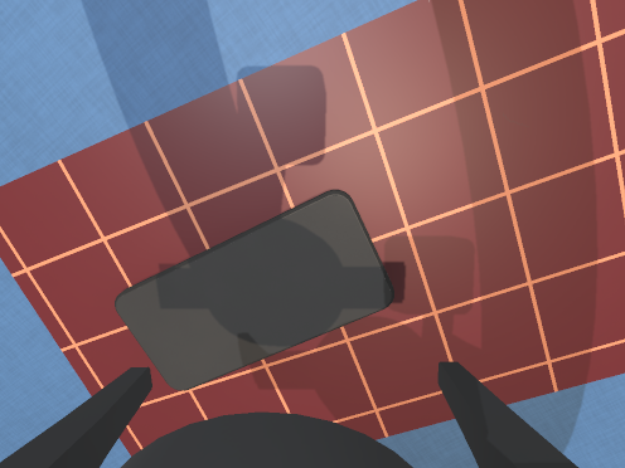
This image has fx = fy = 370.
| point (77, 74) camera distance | 19 cm. |
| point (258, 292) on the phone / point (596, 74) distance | 19.7 cm. |
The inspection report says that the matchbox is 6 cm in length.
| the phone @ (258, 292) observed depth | 20.5 cm. |
